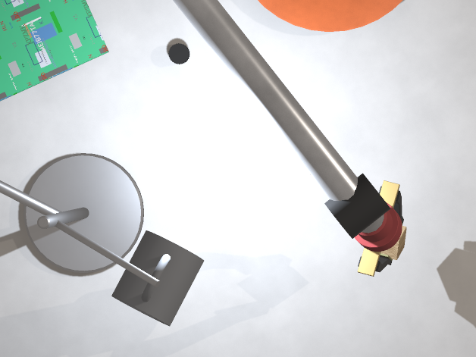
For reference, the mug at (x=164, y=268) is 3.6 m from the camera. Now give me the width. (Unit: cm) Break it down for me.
Distance = 360.0 cm (from the question)
Endpoints: (129, 262), (186, 293)
Apparent size = sqrt((186 - 129)^2 + (293 - 262)^2) = 65 px
Focal length ≈ 2570 px
Real size = distance * apparent size / focal length = 360.0 * 65 / 2570 = 9.1 cm
